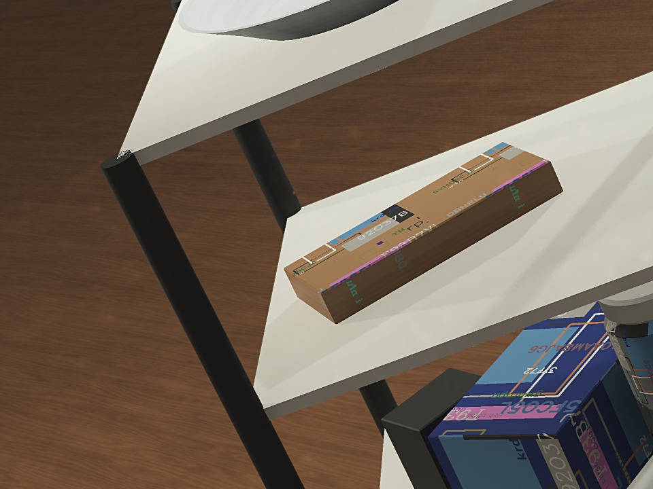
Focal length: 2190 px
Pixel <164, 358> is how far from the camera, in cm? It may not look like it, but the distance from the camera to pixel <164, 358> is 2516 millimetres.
251.6
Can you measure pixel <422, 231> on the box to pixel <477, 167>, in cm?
7
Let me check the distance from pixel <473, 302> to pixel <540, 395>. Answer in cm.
10.6
